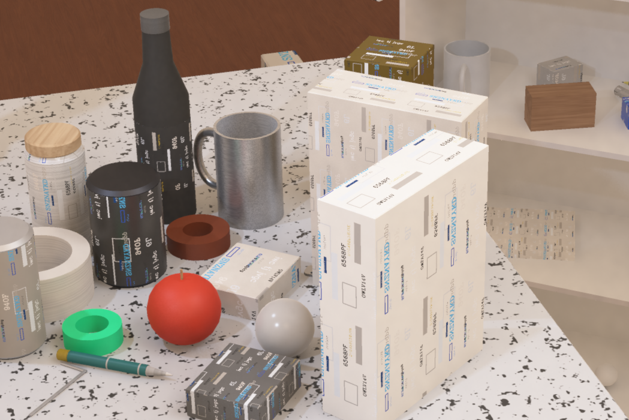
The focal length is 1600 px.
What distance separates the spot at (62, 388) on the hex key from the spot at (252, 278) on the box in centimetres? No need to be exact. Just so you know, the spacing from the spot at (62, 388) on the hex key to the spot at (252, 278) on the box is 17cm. 17
